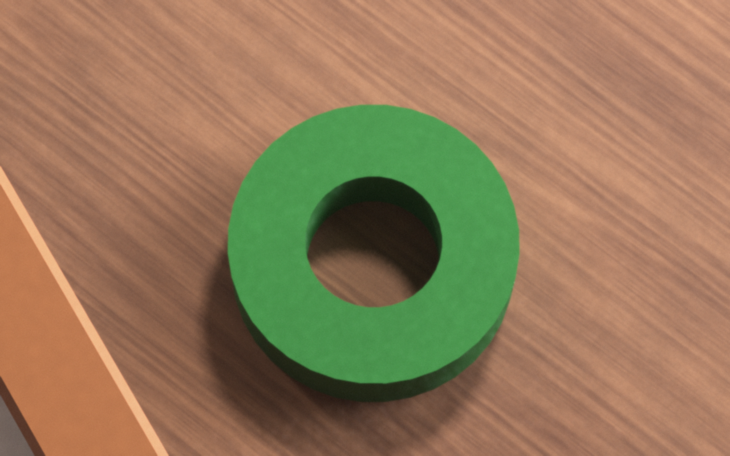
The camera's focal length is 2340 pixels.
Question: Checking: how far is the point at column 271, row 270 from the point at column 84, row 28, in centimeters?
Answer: 8.5cm.

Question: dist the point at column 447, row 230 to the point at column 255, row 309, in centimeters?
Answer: 4.9cm.

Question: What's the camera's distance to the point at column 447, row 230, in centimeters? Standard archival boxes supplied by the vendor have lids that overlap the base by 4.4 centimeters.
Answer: 54.6cm.

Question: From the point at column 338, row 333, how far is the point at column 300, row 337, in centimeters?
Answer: 0.9cm.

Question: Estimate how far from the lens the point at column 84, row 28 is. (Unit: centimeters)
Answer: 58.1cm.

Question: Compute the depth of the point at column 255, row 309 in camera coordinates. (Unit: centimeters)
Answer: 54cm.

